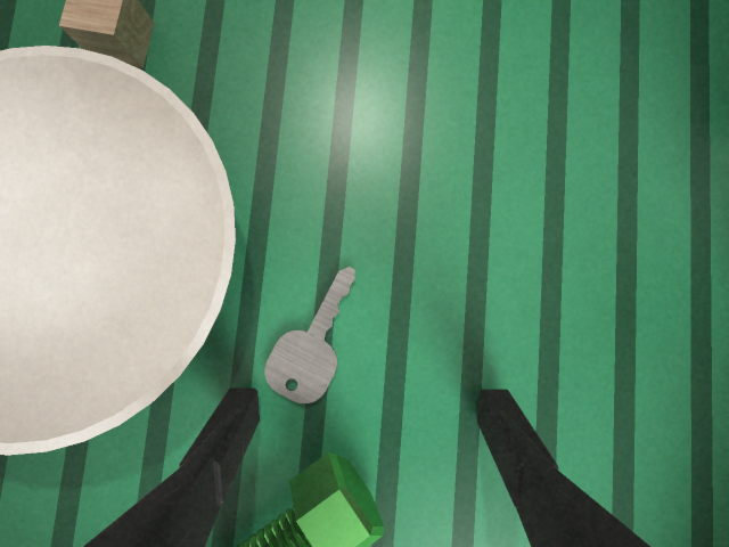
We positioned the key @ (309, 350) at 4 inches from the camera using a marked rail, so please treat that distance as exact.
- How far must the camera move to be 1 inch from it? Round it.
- That comes to 3 inches.
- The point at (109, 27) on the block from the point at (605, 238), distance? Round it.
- Straight line: 5 inches.
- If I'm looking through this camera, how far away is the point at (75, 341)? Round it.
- It's 4 inches away.
